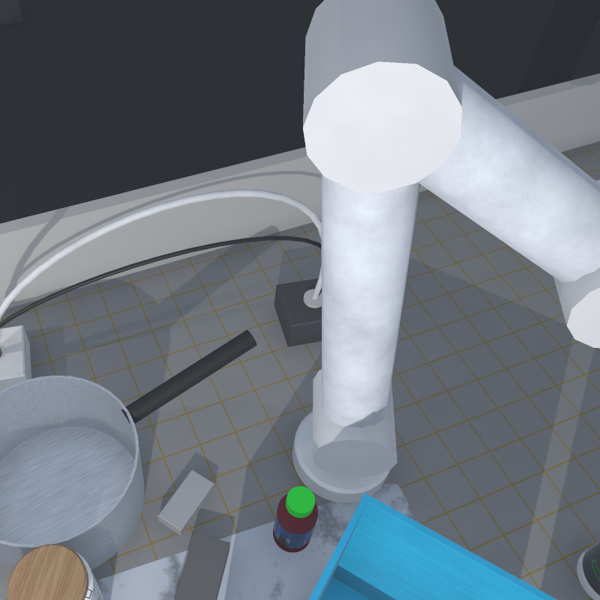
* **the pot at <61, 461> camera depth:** 83.3 centimetres
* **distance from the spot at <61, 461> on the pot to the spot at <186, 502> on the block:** 16.8 centimetres
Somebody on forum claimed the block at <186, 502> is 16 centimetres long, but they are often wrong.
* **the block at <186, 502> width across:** 3.5 centimetres
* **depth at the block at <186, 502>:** 79 centimetres
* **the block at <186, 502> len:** 7.2 centimetres
